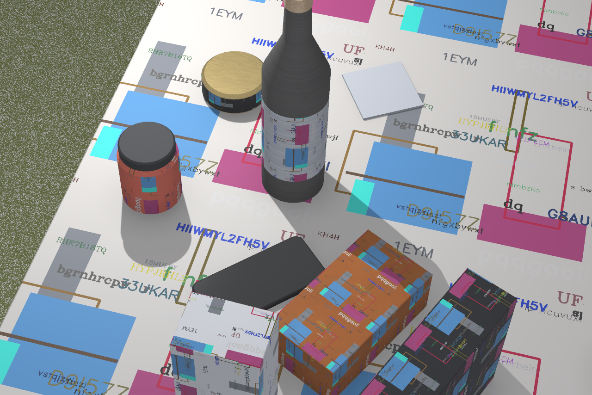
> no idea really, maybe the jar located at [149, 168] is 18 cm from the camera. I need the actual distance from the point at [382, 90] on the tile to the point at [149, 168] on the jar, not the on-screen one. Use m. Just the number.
0.36
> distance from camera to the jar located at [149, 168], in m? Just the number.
1.32
